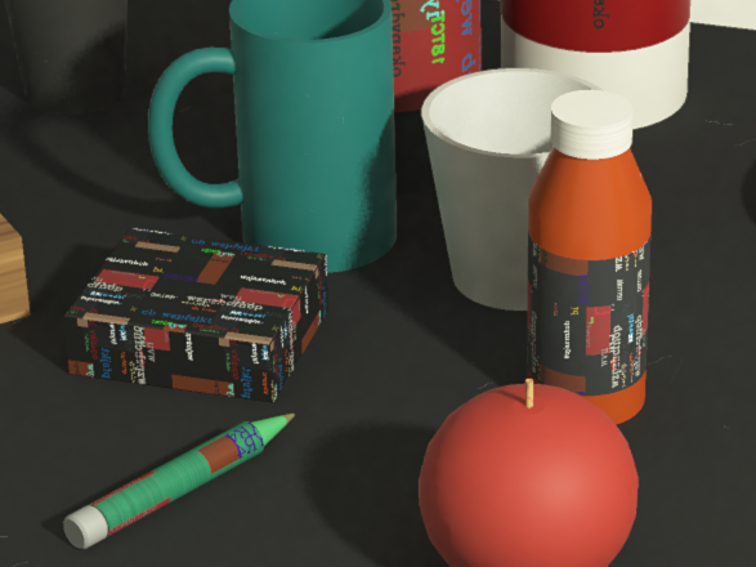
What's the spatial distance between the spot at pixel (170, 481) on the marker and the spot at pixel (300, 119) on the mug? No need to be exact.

0.18 metres

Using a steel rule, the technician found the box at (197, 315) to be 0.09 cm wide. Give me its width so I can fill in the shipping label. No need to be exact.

That 0.09 cm doesn't fit this picture. I'd estimate 0.09 metres.

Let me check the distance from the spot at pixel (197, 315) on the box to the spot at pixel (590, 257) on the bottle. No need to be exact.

0.16 metres

